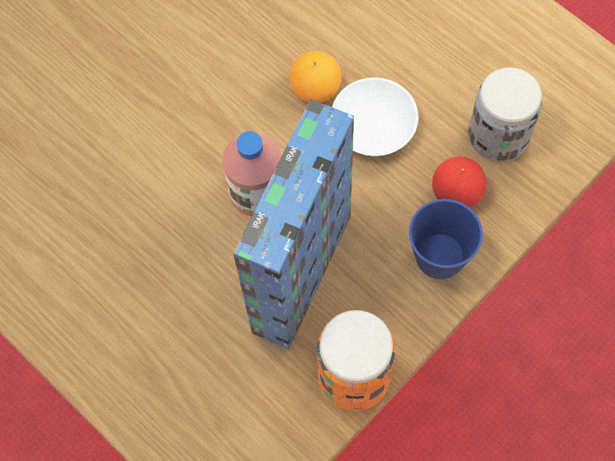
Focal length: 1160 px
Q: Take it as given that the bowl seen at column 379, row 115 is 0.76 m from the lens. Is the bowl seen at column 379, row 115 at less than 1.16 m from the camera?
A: yes
